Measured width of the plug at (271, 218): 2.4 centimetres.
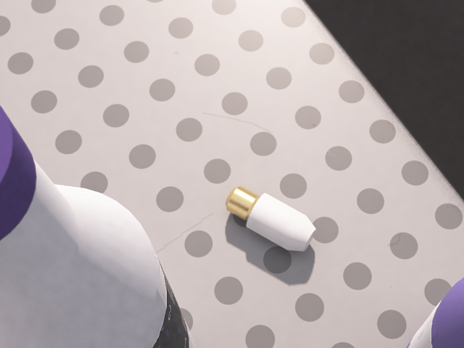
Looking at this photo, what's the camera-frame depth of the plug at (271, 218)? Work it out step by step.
Physical span: about 2.4 cm (given)
Opposite edges: (260, 234), (279, 201)
Span in the image = sqrt((279 - 260)^2 + (234 - 201)^2) = 38 px
Focal length: about 830 px
Depth = focal length * physical span / span in the image = 830 * 2.4 / 38 = 52.4 cm
